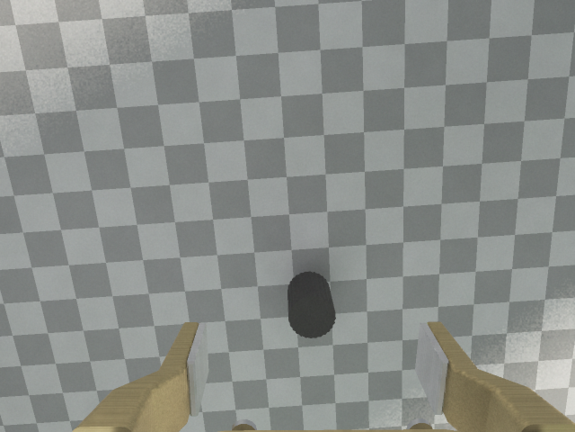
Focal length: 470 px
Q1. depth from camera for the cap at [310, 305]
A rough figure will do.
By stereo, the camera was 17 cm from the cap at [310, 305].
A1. 17 cm

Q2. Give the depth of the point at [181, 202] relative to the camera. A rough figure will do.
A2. 18 cm

